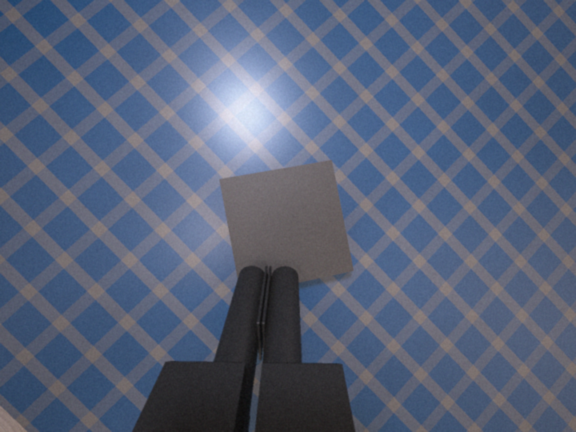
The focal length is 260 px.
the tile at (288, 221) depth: 5.7 in.
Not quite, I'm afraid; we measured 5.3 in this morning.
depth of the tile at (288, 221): 5.3 in.
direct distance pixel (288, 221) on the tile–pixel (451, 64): 5.5 in.
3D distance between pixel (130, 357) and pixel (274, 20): 7.9 in.
